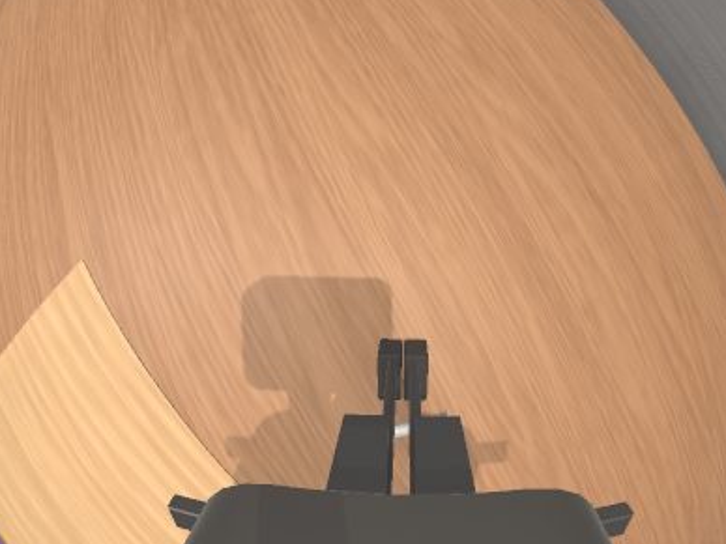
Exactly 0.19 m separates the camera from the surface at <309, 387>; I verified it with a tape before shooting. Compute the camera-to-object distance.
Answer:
Measured from the camera, the surface at <309, 387> is 0.19 m away.
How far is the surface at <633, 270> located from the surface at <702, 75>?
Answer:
A straight line from the surface at <633, 270> to the surface at <702, 75> would be 0.19 m long.
